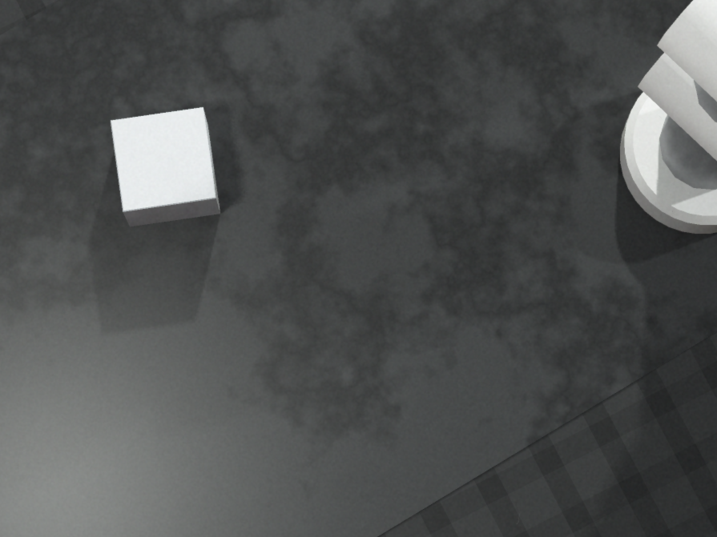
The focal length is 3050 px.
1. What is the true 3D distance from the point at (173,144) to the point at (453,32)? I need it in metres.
About 0.16 m.
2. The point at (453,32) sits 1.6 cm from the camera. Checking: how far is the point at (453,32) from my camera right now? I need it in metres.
About 1.56 m, going by the photo. Is 1.6 cm a typo?
